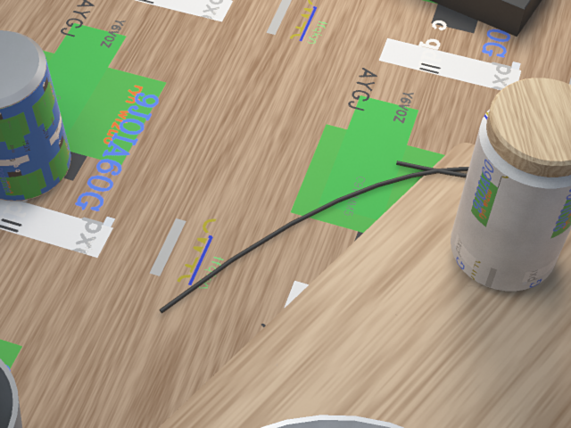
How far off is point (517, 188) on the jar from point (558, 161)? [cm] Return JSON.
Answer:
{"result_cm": 3.2}
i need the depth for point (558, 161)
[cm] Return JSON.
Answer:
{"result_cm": 57.9}
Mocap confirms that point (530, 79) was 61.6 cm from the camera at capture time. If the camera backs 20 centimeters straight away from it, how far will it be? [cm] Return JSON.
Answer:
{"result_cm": 81.6}
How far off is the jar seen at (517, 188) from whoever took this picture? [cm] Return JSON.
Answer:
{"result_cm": 59.9}
